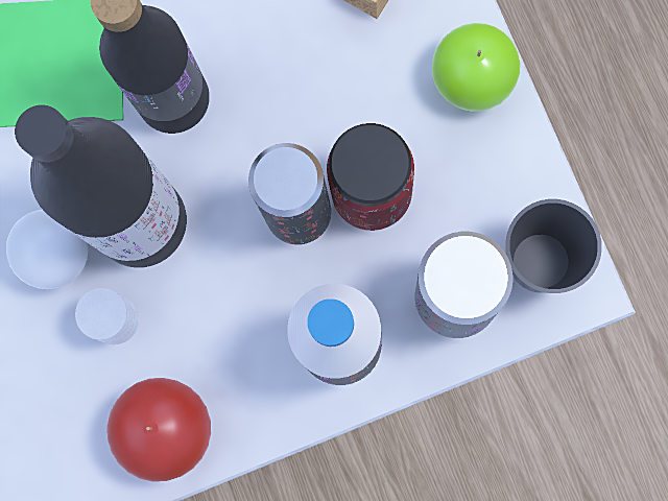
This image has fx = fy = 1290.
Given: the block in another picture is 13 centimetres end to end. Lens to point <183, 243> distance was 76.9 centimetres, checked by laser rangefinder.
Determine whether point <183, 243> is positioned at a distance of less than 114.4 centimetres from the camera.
yep

